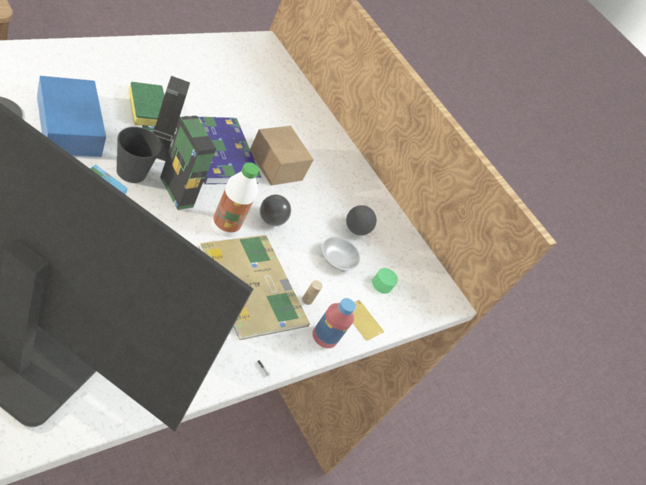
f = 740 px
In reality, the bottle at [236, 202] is 6 cm wide.
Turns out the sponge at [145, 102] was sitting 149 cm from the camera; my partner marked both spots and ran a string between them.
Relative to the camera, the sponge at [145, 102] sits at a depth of 149 cm.
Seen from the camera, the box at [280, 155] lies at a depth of 147 cm.
